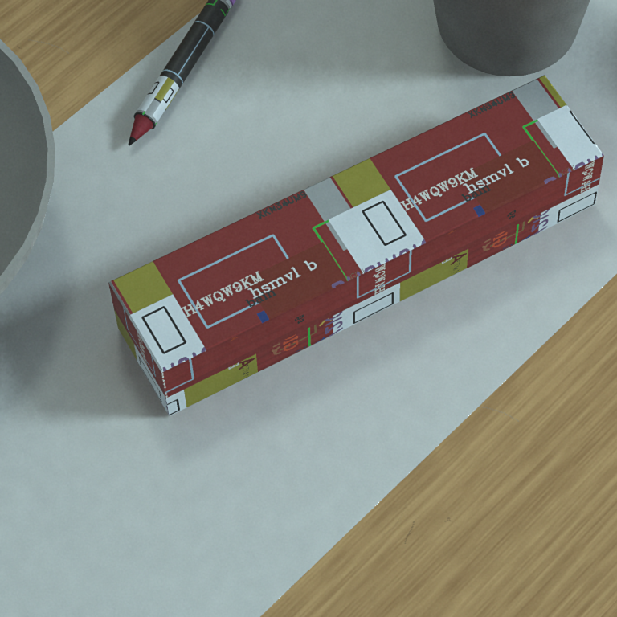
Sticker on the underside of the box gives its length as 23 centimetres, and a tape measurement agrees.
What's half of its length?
That comes to 11.5 centimetres.

